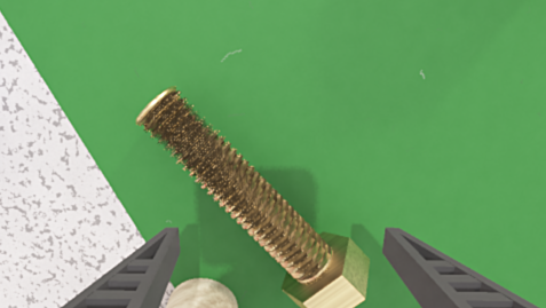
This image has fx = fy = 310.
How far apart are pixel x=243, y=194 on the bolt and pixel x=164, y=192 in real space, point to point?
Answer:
Close to 4.4 cm.
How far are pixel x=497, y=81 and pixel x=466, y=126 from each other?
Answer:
Roughly 1.9 cm in a straight line.
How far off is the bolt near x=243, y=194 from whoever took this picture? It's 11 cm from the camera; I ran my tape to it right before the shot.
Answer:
That's 11 cm.
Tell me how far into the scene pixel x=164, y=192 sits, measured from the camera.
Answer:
That's 13.2 cm.
